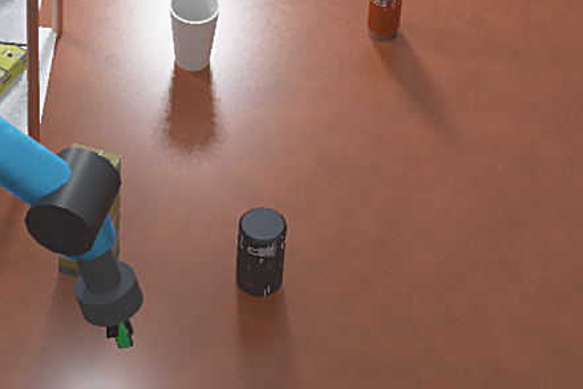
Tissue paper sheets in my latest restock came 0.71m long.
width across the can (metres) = 0.06
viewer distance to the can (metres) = 4.13
